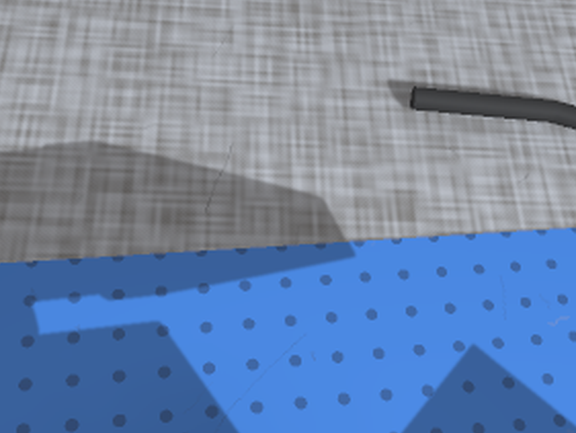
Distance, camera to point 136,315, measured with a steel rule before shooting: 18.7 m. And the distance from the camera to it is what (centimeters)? 18.7 m can't be right. It looks like about 18.7 cm.
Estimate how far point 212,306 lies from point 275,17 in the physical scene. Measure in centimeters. 9.2 cm or so.
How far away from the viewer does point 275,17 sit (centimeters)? Somewhere near 23.7 cm.
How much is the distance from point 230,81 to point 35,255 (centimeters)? About 6.9 cm.
